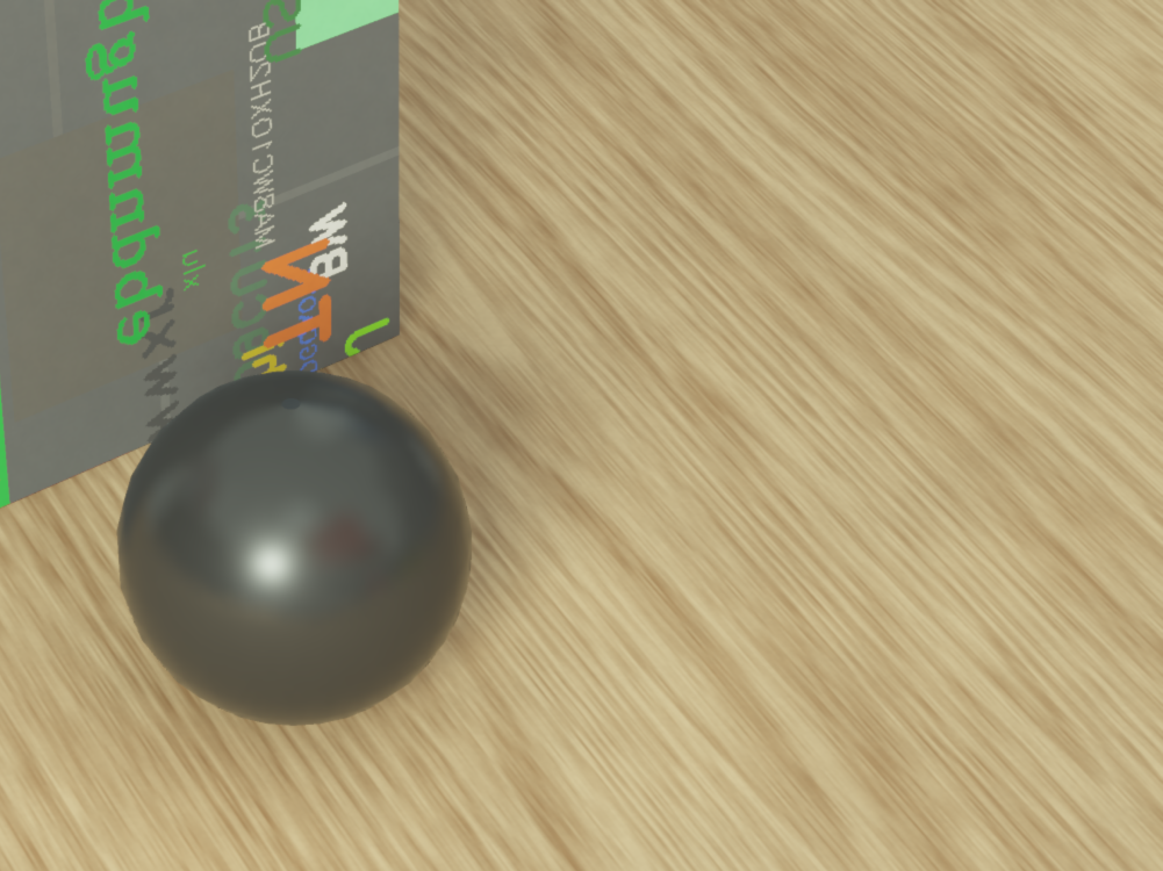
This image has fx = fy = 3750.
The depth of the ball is 40.2 cm.
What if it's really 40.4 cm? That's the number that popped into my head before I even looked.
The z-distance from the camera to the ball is 40.2 cm.
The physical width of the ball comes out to 3.9 cm.
